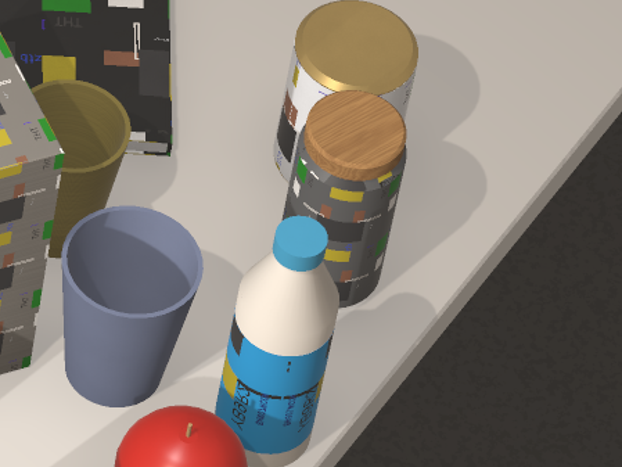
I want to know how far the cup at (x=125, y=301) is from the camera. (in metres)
It's about 4.13 m away.
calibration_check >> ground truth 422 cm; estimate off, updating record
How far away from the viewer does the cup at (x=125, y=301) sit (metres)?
4.22 m.
